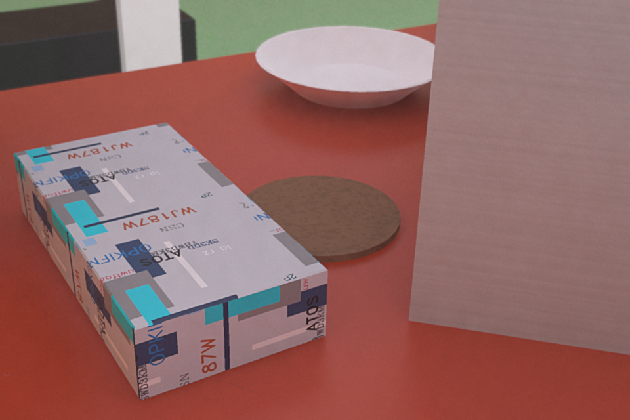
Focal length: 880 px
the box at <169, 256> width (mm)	95
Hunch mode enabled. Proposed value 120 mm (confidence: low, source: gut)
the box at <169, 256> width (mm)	95
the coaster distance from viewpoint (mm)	493
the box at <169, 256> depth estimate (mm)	390
